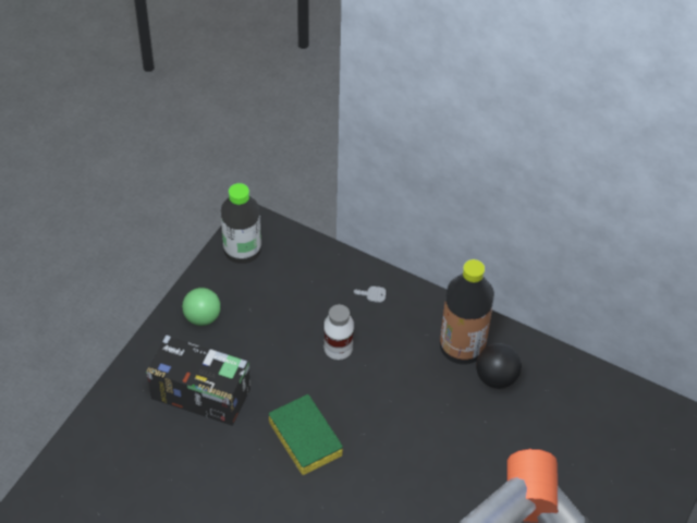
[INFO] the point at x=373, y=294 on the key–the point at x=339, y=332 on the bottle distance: 0.14 m.
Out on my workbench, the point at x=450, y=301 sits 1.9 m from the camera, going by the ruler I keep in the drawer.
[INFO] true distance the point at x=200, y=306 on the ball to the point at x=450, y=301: 0.36 m.
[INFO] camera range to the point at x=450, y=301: 1.9 m.
